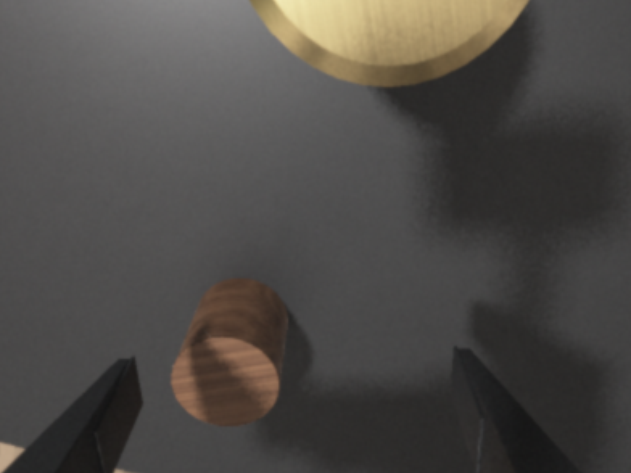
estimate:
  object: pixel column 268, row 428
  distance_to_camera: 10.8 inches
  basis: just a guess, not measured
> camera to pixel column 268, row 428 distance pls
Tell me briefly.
Pixel column 268, row 428 is at a depth of 11.9 inches.
